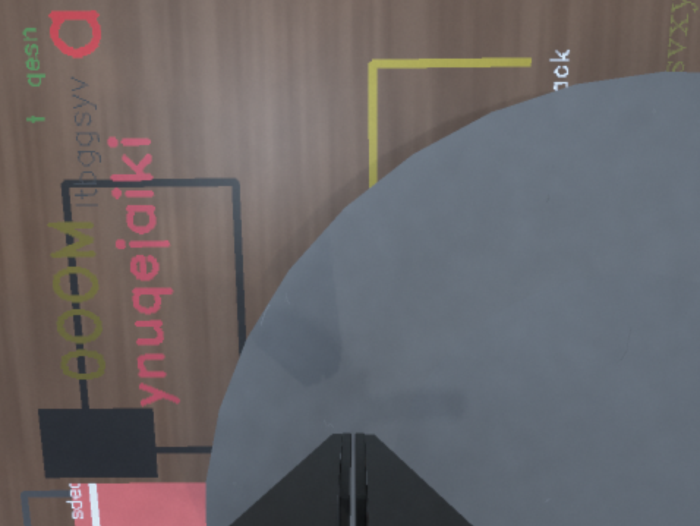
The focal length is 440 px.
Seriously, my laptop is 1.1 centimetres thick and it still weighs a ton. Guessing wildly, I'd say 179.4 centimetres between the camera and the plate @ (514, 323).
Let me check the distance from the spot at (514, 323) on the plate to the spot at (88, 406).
Around 13.7 centimetres.
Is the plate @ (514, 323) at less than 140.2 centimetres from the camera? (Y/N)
Y.
